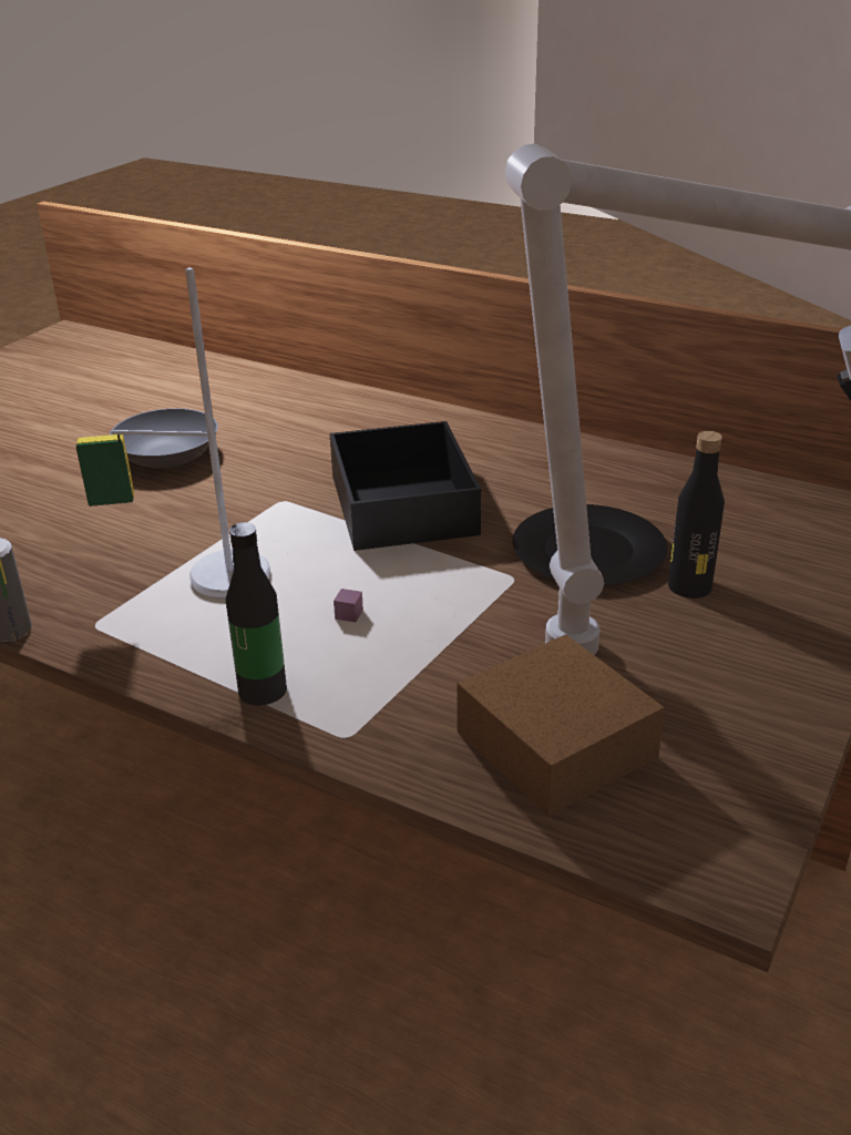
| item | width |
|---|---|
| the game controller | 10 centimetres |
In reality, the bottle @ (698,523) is 6 centimetres wide.
